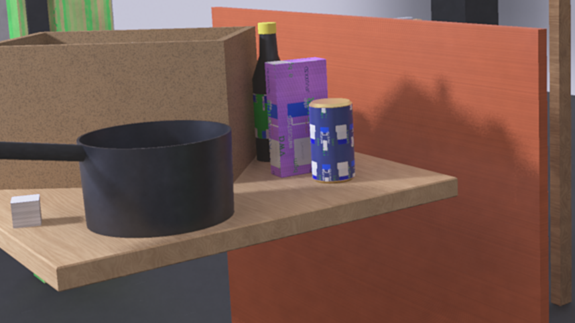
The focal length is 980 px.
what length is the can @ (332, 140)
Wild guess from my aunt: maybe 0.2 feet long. 0.4 feet
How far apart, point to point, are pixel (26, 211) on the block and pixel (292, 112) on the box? 1.4 feet
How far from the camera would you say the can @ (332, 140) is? 4.8 feet
